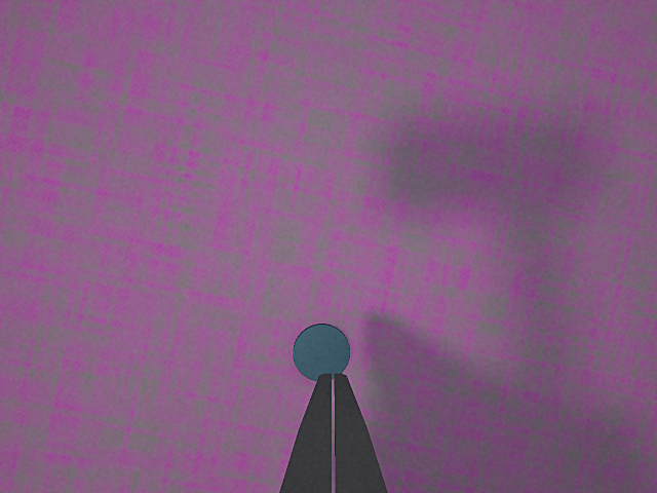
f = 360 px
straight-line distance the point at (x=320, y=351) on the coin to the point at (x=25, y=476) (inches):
4.7
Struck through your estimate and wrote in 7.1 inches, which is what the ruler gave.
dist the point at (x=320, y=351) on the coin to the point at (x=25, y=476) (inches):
7.1
